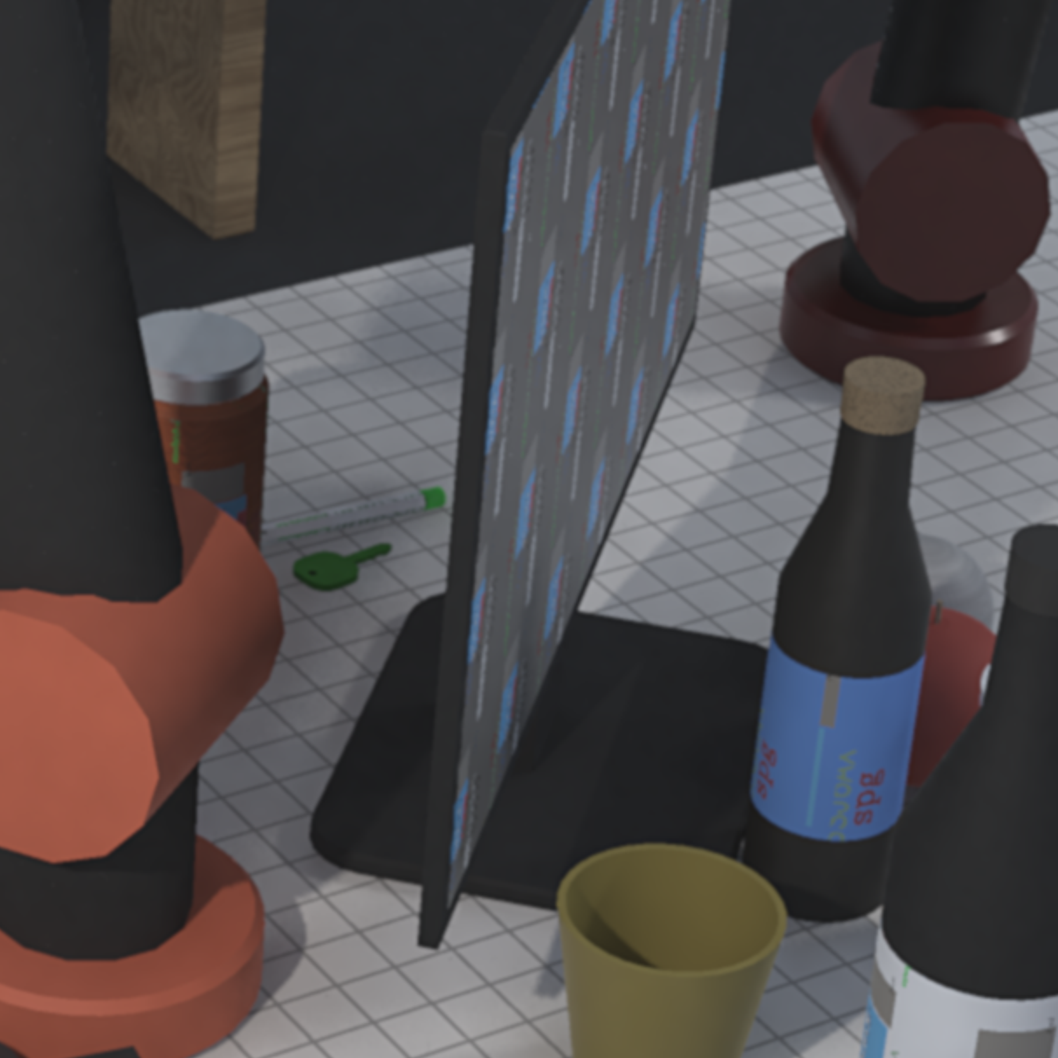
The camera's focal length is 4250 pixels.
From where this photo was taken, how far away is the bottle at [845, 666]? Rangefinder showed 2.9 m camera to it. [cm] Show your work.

Depth ≈ 290.0 cm, as given
Answer: 290.0 cm
